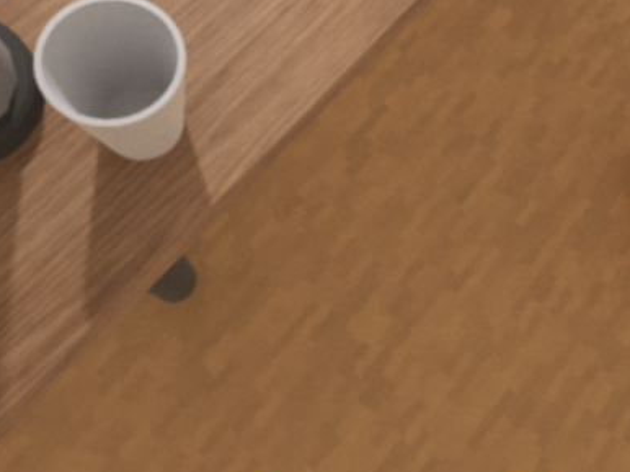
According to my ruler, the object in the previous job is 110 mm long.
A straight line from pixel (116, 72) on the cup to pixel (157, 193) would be 71 mm long.
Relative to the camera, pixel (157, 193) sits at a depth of 346 mm.
